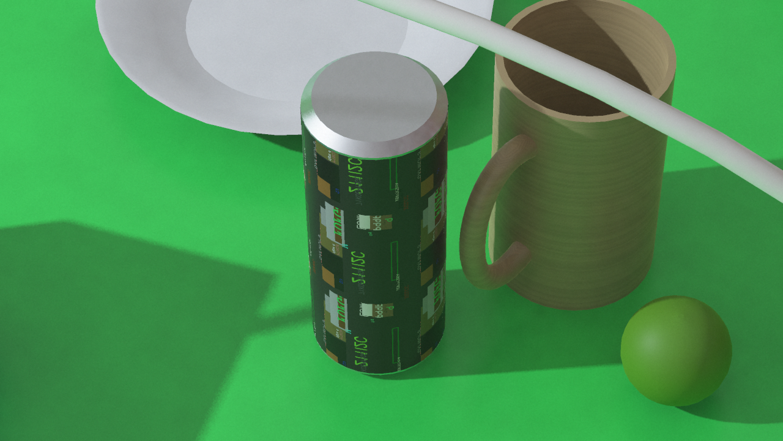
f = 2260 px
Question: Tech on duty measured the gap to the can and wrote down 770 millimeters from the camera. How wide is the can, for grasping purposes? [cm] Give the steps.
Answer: Depth ≈ 77.0 cm (as stated)
Edge pixels: (306, 213), (446, 213)
Size in the image = 446 - 306 = 140 px
Actual size = depth × size in the image / focal length = 77.0 × 140 / 2260 = 4.8 cm
